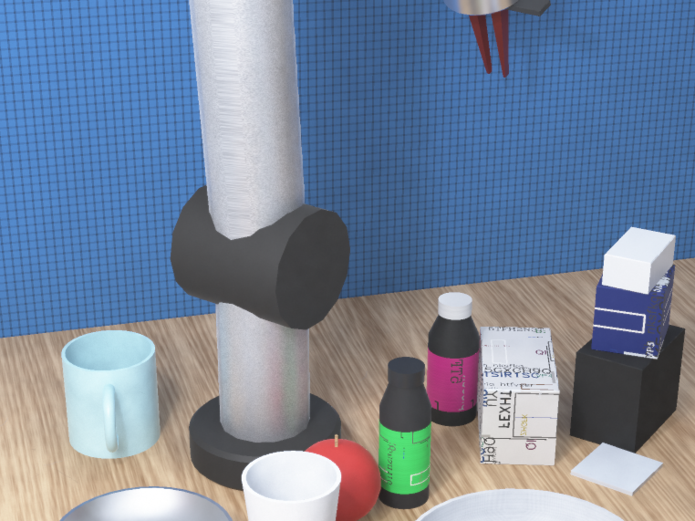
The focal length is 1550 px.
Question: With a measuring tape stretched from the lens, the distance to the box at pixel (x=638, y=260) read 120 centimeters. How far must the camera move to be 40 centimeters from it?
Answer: 80 centimeters.

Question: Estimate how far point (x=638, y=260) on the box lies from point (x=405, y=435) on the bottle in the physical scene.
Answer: 23 centimeters.

